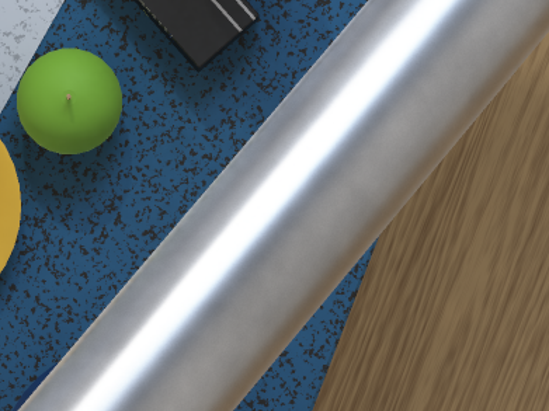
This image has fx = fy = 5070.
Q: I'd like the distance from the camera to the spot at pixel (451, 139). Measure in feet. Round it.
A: 9
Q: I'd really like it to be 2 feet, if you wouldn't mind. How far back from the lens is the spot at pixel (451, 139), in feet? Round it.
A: 9
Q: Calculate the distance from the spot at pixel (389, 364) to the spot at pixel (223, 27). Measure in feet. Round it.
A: 3
